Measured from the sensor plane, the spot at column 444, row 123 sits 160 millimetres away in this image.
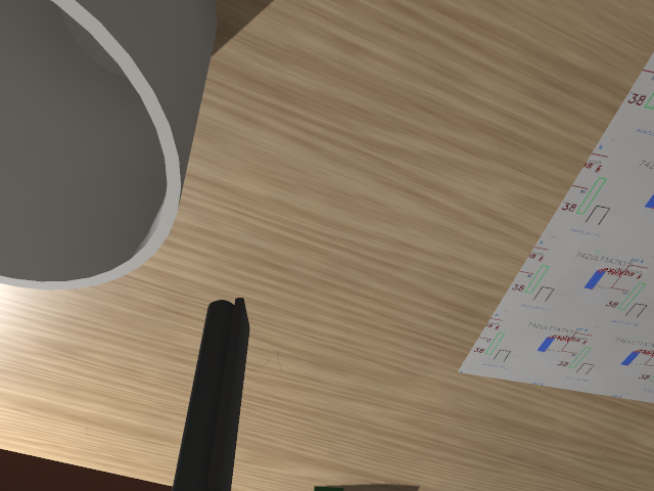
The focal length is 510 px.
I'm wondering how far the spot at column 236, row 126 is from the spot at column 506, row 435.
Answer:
218 millimetres
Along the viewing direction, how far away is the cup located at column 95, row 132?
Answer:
133 millimetres
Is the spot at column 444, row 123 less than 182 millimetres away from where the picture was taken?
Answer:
Yep
